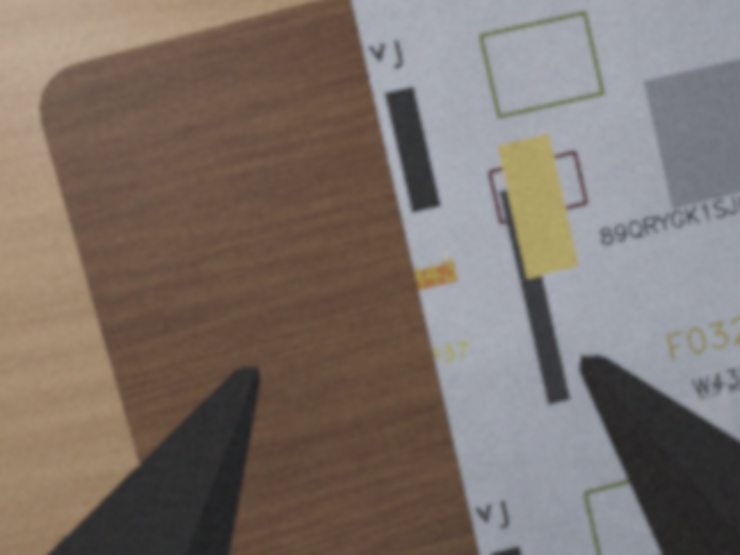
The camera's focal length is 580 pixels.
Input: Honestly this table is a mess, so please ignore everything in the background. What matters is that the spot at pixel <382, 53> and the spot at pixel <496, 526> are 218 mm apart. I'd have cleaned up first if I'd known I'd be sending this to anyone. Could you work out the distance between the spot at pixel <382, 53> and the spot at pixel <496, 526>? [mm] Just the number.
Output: 218
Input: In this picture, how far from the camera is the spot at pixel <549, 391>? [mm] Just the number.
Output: 270
